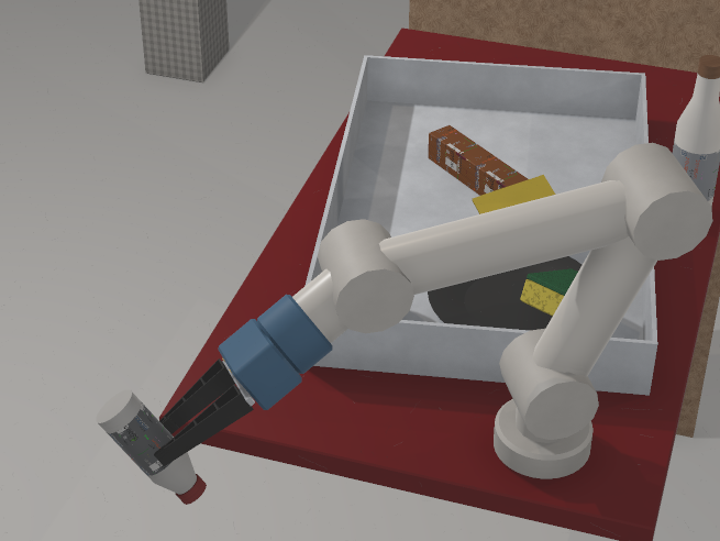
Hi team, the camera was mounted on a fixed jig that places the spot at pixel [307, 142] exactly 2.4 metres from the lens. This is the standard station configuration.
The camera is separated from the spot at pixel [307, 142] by 2.4 metres.
